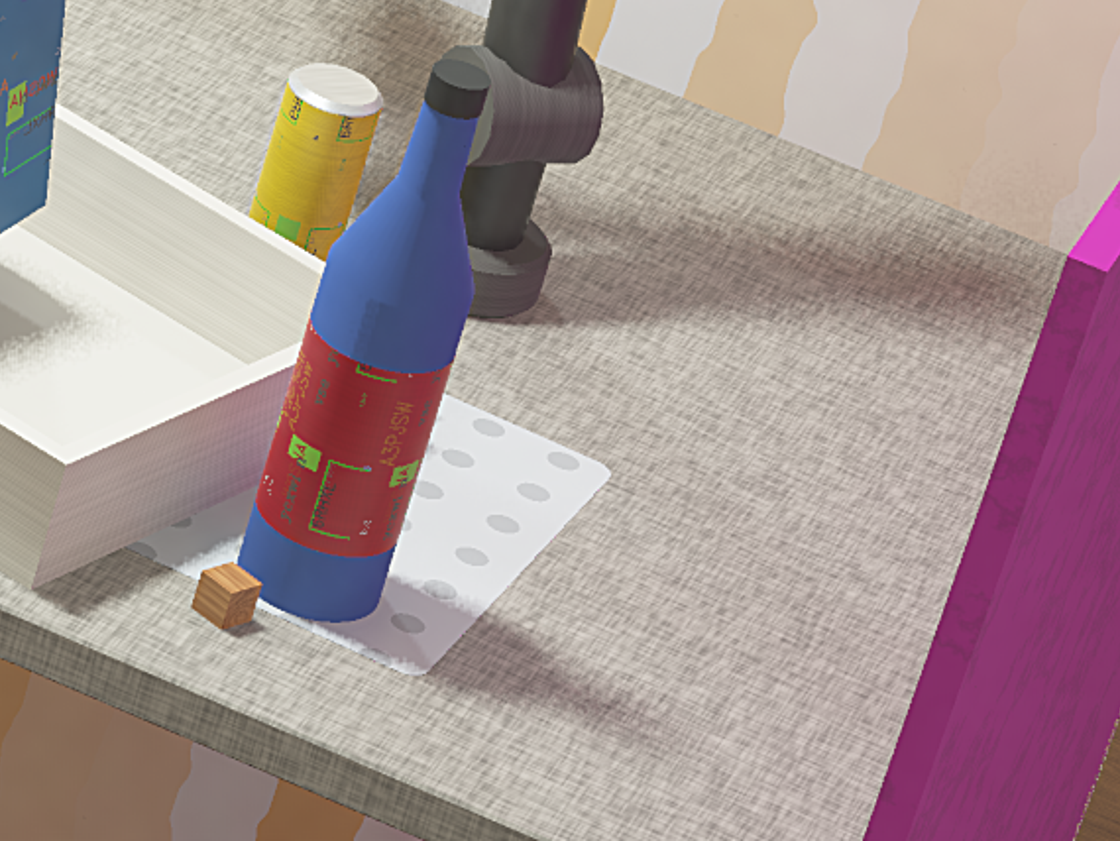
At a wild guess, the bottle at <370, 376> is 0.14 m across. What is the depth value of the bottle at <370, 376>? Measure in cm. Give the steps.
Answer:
Real size: about 7.5 cm
Opposite edges: (309, 317), (452, 360)
Apparent size = sqrt((452 - 309)^2 + (360 - 317)^2) = 149 px
Focal length: about 7380 px
Depth = focal length * real size / apparent size = 7380 * 7.5 / 149 = 371.5 cm
